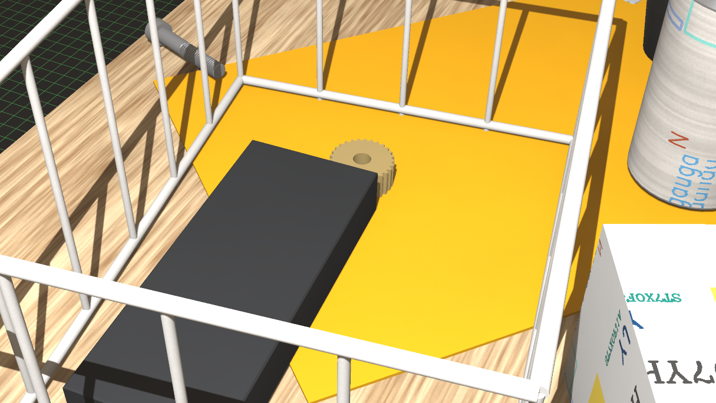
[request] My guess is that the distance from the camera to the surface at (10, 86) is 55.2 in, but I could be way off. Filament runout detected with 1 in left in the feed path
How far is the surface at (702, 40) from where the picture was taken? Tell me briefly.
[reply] The z-distance from the camera to the surface at (702, 40) is 17.7 in.
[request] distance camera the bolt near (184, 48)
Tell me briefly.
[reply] Relative to the camera, the bolt near (184, 48) sits at a depth of 23.6 in.
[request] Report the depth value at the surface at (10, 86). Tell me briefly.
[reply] In camera coordinates, the surface at (10, 86) has a depth of 74.8 in.
